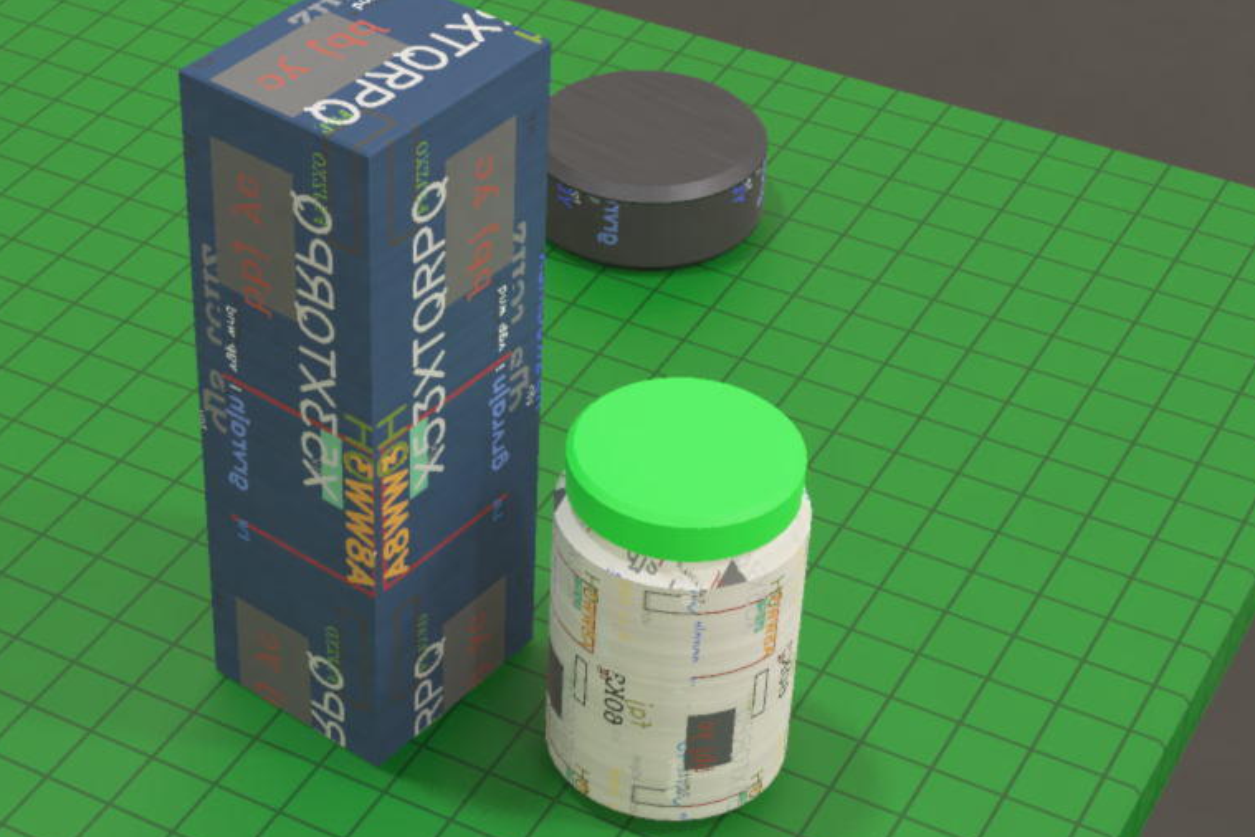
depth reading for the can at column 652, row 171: 96 cm.
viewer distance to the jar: 71 cm.
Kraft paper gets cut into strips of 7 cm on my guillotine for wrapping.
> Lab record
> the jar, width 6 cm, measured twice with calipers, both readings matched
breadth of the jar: 6 cm.
